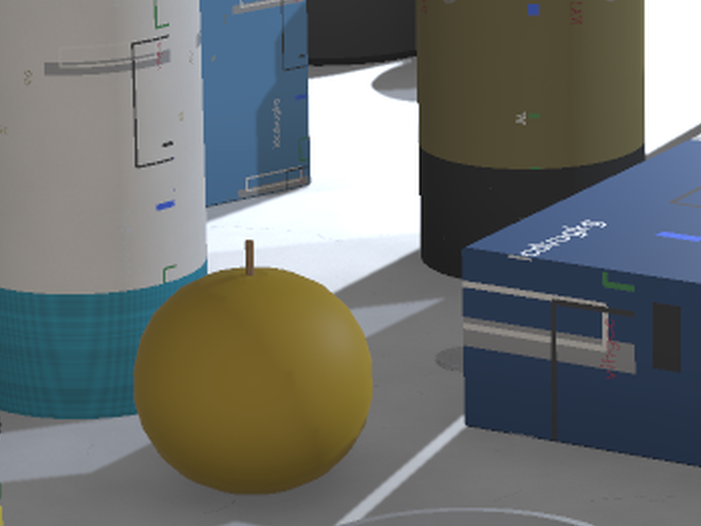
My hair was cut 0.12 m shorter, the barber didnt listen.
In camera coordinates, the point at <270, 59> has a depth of 1.84 m.
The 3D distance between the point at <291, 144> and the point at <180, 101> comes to 0.25 m.
